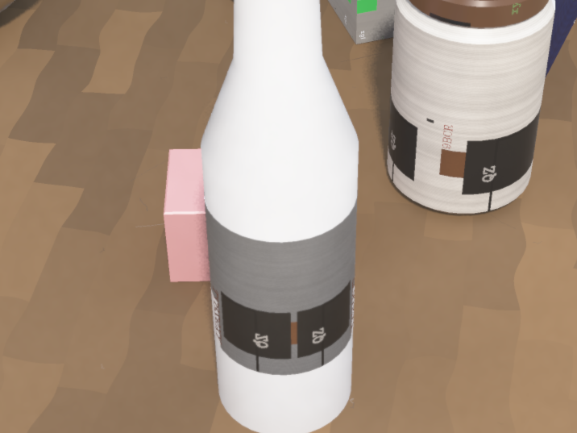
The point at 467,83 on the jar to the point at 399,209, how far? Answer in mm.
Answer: 92 millimetres.
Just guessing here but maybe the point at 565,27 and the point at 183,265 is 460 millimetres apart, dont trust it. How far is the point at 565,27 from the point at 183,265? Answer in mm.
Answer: 294 millimetres.
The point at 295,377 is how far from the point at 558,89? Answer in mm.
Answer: 297 millimetres.
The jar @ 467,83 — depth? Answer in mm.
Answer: 607 millimetres.
